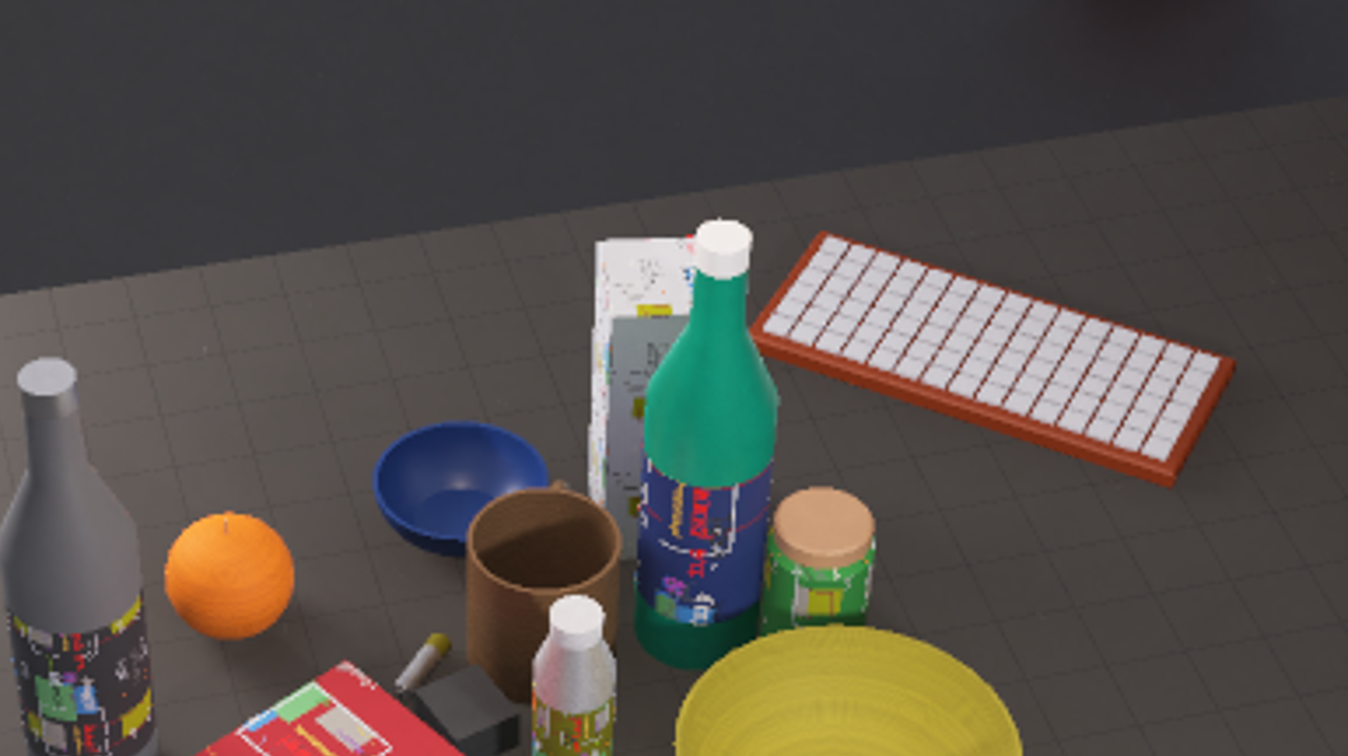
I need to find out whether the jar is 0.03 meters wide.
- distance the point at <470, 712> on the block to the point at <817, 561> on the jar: 0.22 meters
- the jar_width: 0.06 meters
